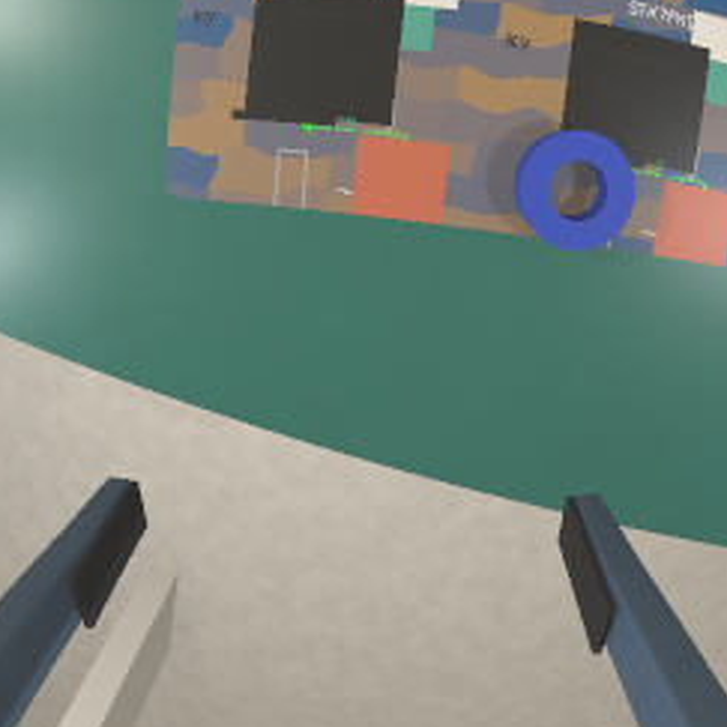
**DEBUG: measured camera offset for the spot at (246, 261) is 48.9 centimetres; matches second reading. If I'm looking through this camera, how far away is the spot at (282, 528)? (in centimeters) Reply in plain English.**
It's 217.4 centimetres away.

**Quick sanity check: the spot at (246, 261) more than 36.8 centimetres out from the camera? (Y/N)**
Y

